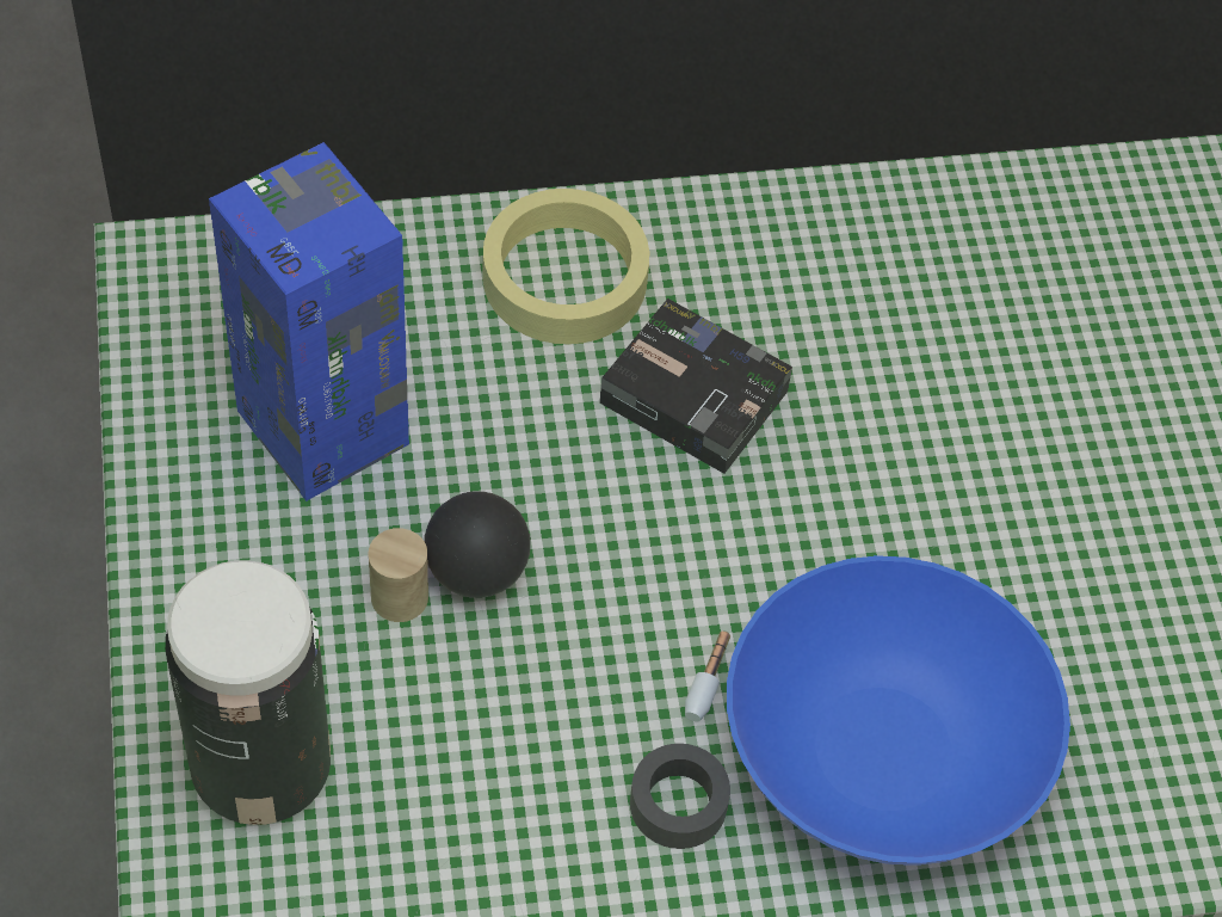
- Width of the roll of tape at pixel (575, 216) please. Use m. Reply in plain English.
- The roll of tape at pixel (575, 216) measures 0.1 metres across.
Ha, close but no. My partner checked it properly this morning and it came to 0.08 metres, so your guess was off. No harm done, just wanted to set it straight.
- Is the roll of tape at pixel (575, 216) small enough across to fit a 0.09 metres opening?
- Yes.
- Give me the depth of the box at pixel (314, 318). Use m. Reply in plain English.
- Relative to the camera, the box at pixel (314, 318) sits at a depth of 1.01 metres.
